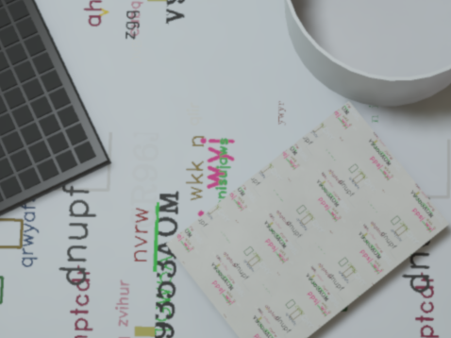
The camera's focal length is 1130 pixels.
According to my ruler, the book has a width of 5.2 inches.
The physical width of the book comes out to 5.2 inches.
